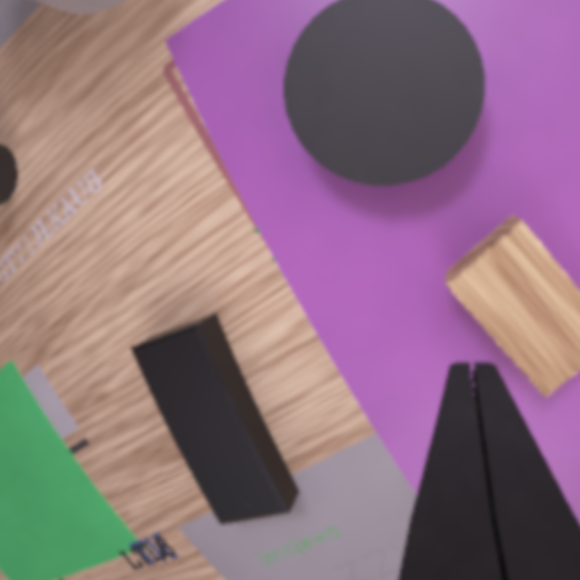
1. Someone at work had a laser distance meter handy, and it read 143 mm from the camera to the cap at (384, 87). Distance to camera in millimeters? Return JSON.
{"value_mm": 143}
